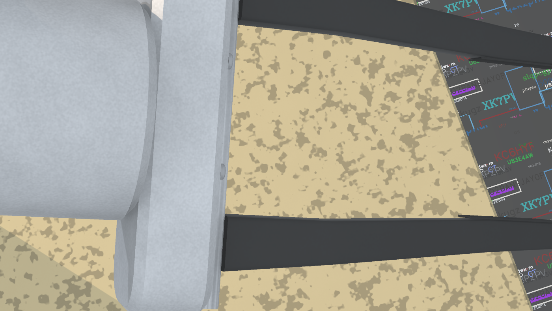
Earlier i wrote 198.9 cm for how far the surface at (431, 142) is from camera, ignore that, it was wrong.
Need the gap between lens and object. Approximately 59.7 cm.
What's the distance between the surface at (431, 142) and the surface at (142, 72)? Approximately 34.2 cm.
